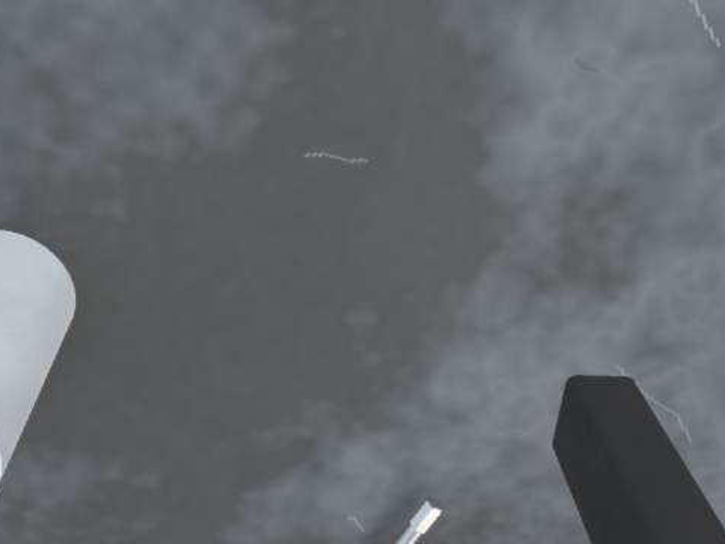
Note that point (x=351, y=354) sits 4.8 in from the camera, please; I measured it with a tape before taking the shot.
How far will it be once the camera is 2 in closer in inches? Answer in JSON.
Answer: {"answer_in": 2.8}
